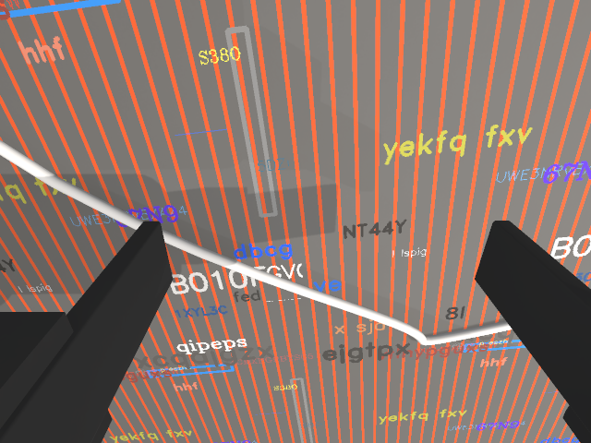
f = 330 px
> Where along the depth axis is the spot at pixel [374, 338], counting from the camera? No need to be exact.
About 19 cm
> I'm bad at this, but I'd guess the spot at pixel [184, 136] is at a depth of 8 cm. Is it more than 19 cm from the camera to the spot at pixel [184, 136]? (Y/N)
N
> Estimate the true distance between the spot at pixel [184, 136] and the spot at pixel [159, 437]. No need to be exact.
About 22 cm
